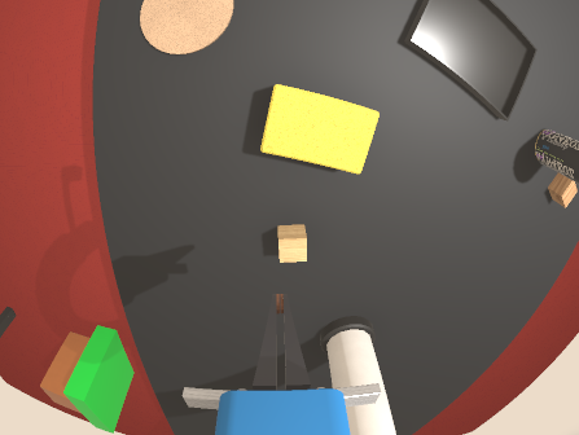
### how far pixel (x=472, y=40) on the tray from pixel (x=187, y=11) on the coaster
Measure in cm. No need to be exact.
I get 30 centimeters.

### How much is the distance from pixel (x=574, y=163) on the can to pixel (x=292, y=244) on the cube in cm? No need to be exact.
Looks like 38 centimeters.

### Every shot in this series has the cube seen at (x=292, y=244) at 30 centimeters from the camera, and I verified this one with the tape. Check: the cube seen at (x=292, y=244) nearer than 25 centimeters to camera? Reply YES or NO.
NO

